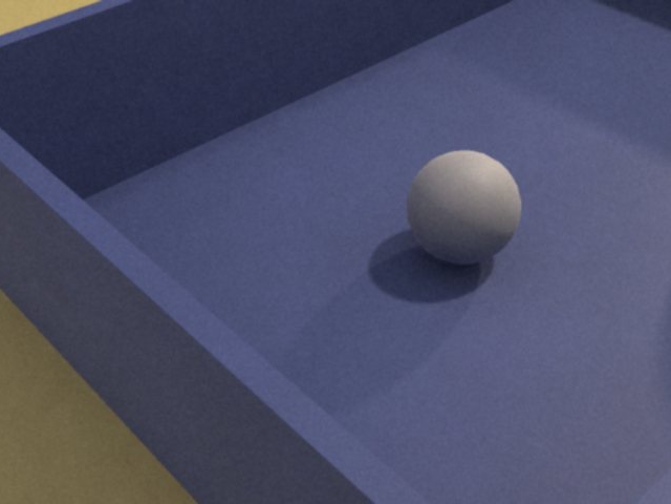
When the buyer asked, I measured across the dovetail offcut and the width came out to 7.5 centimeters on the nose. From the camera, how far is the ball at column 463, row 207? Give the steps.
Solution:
True span ≈ 3.8 cm
Endpoints: (423, 248), (503, 167)
Apparent span = √((503 - 423)² + (248 - 167)²) = 114 px
Focal length ≈ 930 px
Distance = focal length × true span / apparent span = 930 × 3.8 / 114 = 31.0 cm
